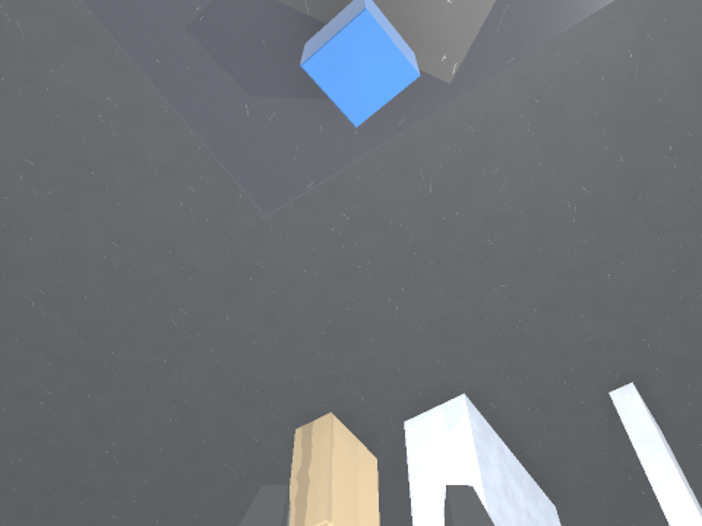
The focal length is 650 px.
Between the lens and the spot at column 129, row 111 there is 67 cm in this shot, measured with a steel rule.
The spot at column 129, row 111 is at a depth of 67 cm.
